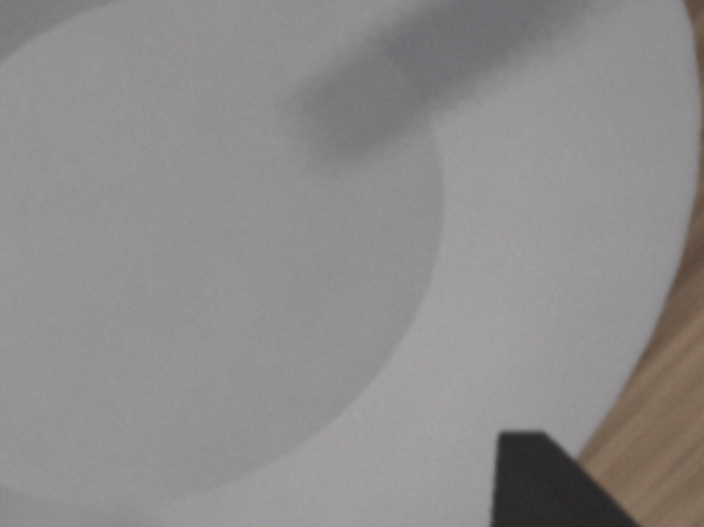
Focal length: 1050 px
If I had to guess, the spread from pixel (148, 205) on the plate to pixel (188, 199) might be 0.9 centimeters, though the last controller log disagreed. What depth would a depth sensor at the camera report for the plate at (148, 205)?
19.4 centimeters.

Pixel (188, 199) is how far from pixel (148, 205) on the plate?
0.8 centimeters.

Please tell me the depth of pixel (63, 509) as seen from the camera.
22.1 centimeters.

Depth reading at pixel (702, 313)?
28.8 centimeters.

